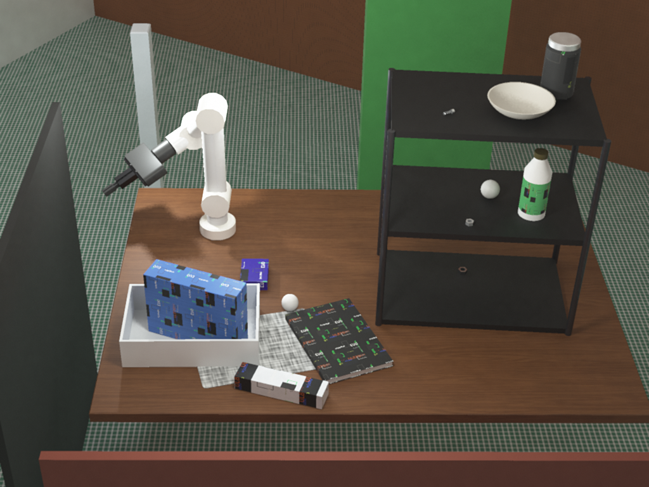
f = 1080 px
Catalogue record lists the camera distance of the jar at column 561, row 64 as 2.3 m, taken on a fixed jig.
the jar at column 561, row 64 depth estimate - 2.3 m.
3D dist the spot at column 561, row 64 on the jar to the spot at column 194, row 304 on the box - 0.9 m.
